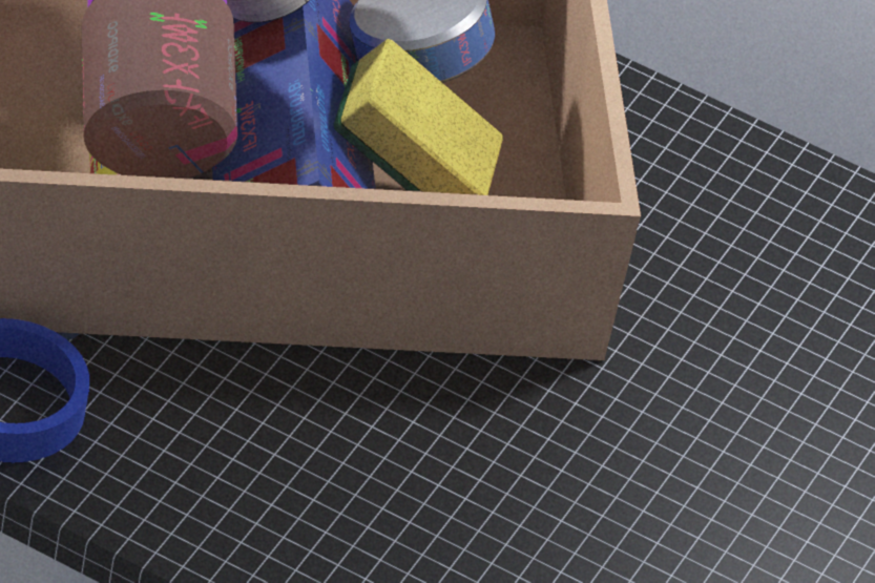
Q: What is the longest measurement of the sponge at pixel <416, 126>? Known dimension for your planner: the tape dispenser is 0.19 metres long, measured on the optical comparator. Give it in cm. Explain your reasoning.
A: Distance ~ 313.4 cm
Edges: (349, 73), (487, 191)
Apparent span = sqrt((487 - 349)**2 + (191 - 73)**2) = 182 px
Focal length ~ 5260 px
Physical span = distance * apparent span / focal length = 313.4 * 182 / 5260 = 10.8 cm
